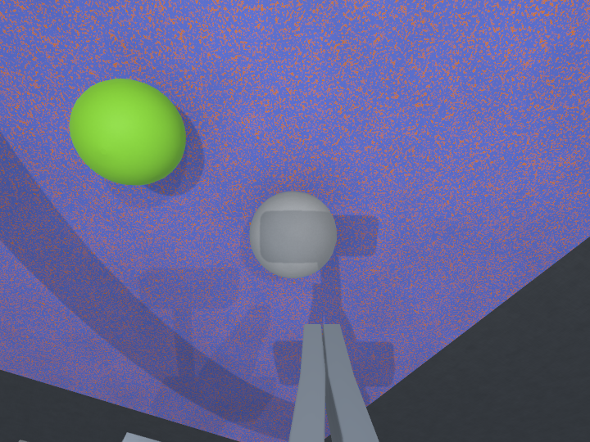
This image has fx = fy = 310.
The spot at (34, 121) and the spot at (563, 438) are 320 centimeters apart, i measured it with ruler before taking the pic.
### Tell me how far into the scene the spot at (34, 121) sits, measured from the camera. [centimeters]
23.6 centimeters

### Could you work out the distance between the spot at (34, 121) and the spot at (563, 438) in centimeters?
320 centimeters

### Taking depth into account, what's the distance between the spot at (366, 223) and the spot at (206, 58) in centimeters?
17.5 centimeters

